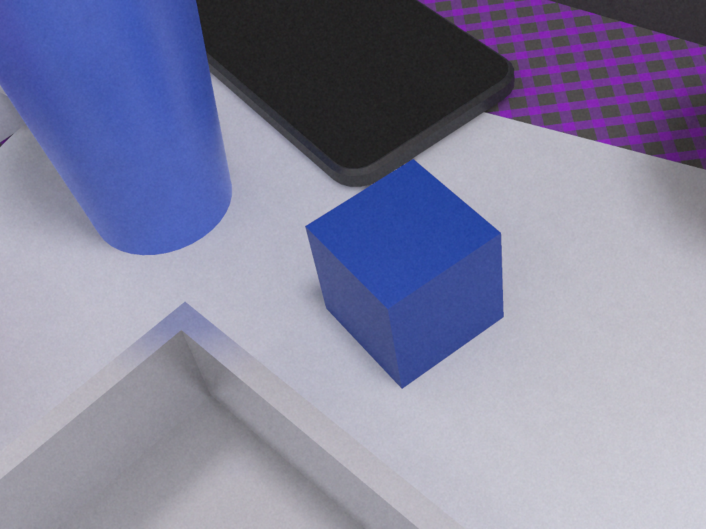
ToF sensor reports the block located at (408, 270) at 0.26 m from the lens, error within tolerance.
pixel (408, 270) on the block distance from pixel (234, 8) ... 0.176 m
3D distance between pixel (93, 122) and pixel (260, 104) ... 0.09 m
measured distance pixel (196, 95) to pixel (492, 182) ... 0.1 m
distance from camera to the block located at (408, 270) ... 0.26 m
